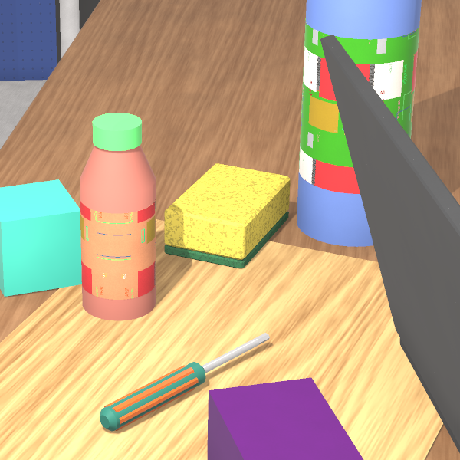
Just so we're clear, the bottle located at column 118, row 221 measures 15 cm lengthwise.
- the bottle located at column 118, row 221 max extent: 15 cm.
